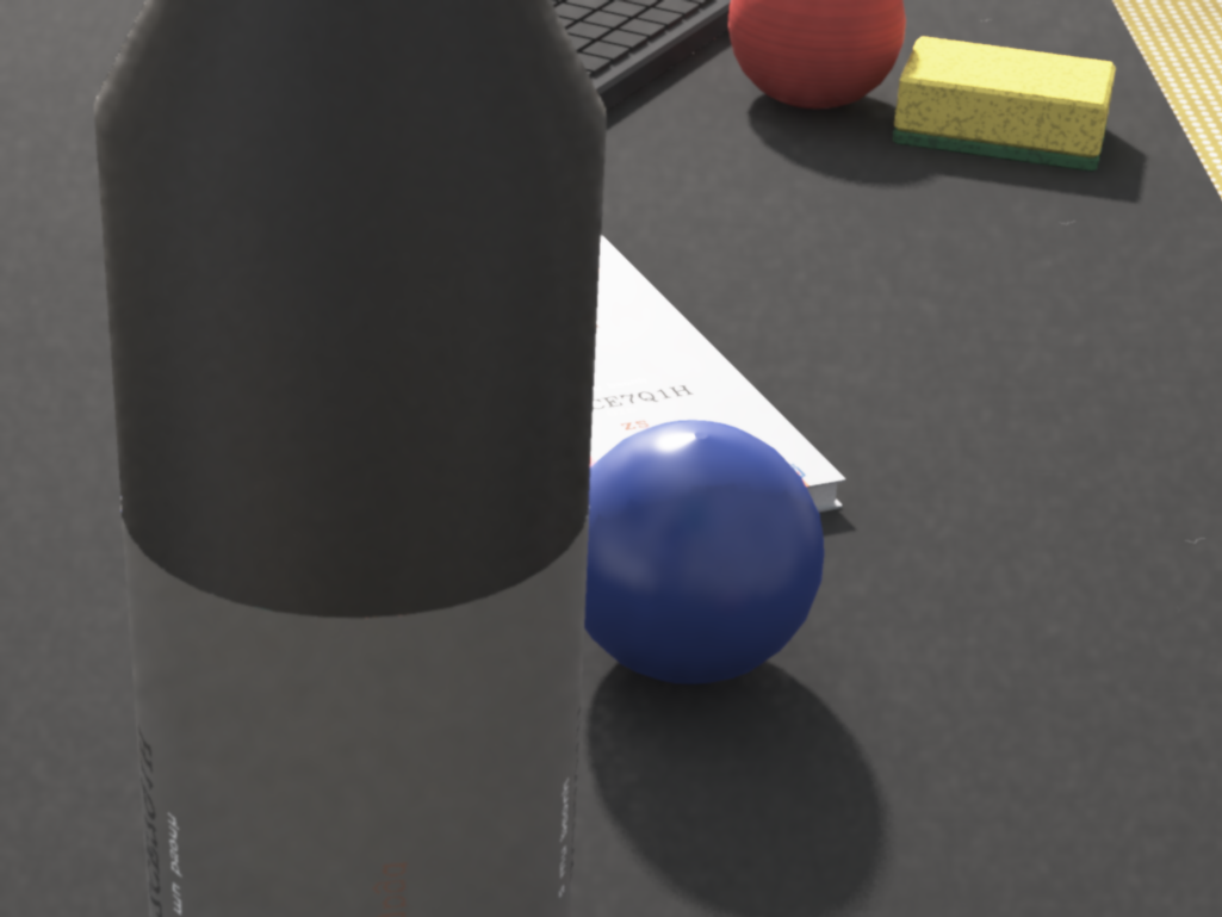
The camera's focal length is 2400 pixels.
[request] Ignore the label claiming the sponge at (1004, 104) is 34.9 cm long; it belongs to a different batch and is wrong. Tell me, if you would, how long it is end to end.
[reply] 9 cm.
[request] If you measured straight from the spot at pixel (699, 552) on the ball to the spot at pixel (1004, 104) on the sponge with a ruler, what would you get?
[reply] 46.1 cm.
